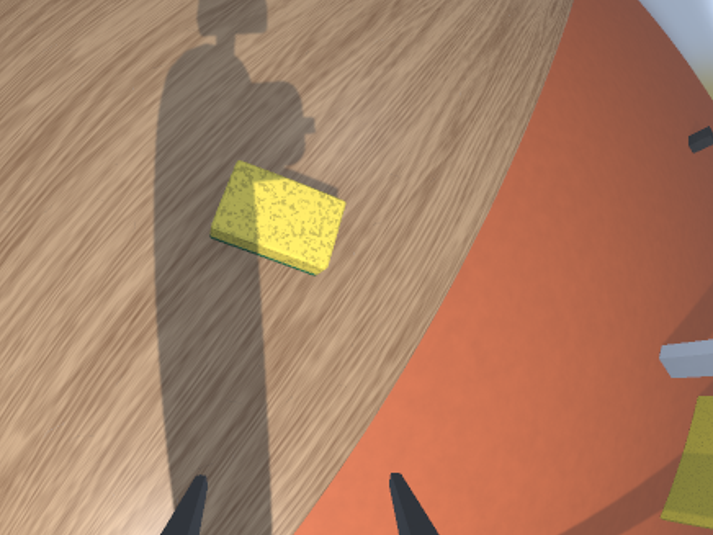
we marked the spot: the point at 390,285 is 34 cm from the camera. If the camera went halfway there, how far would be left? 17 cm
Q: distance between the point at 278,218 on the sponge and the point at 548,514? 125.7 cm
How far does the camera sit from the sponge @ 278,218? 28.8 cm
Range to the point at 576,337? 120.6 cm
